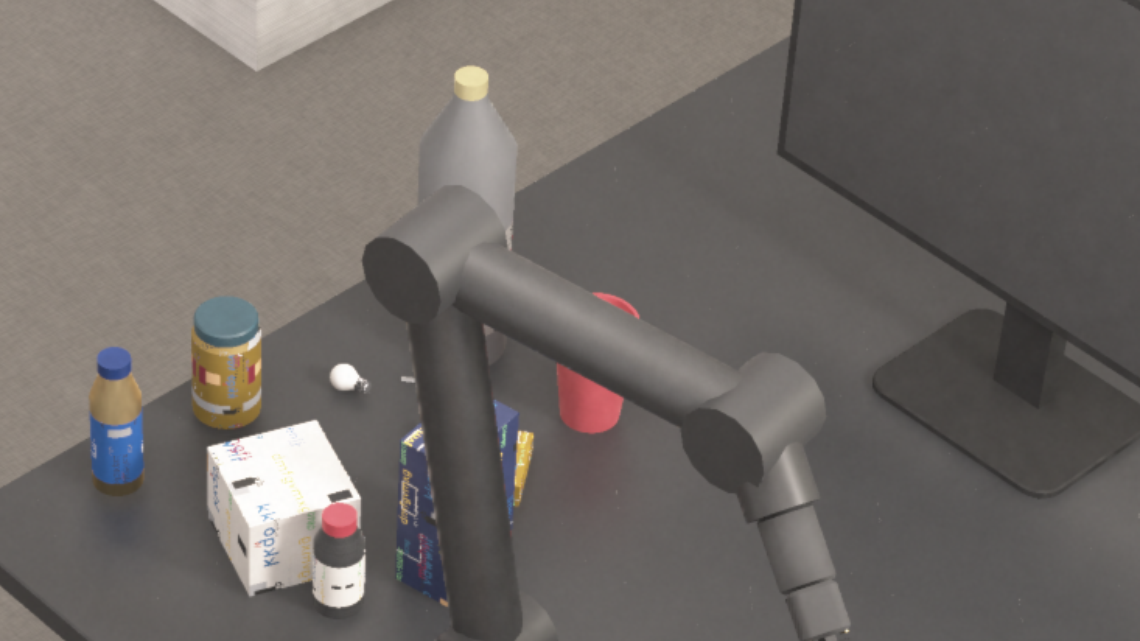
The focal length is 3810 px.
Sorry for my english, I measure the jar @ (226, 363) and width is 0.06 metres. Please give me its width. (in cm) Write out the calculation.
Real span ≈ 6.0 cm, as given
Answer: 6.0 cm
